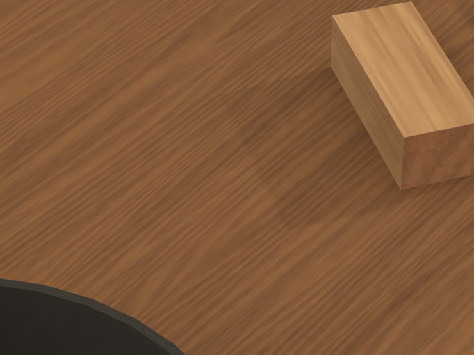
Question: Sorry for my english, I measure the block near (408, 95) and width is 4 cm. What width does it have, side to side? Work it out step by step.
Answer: True size = 4.0 cm (as stated)
Answer: 4.0 cm
